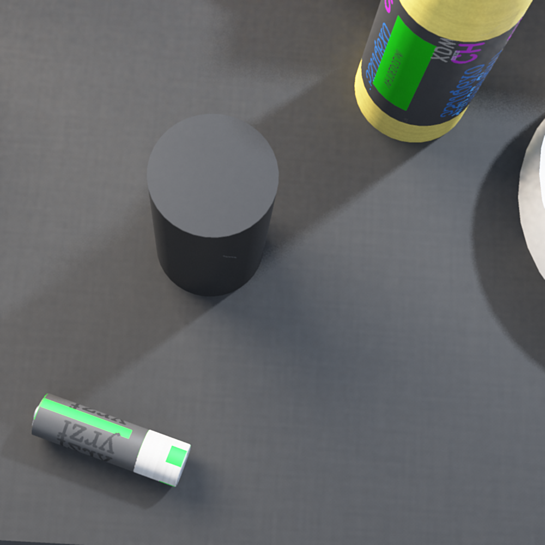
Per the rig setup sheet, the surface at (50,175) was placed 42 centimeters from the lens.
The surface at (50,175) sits 42 centimeters from the camera.
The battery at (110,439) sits 37.7 centimeters from the camera.
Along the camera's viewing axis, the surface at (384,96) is 40.8 centimeters out.
